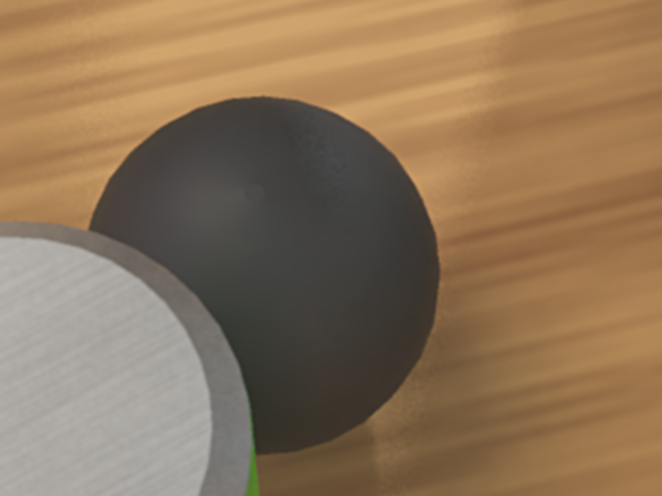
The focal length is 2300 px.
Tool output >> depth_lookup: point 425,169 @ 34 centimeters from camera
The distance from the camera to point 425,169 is 34 centimeters.
